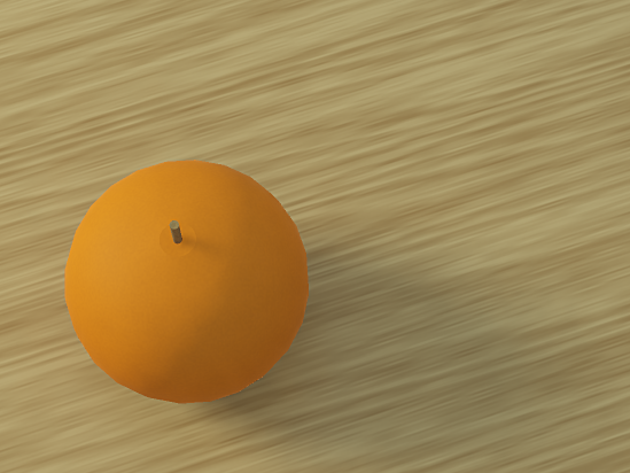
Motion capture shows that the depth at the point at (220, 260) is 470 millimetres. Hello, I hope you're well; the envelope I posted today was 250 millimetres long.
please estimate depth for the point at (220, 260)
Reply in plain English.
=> It's 470 millimetres away.
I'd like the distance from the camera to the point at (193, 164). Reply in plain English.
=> The camera is 491 millimetres from the point at (193, 164).
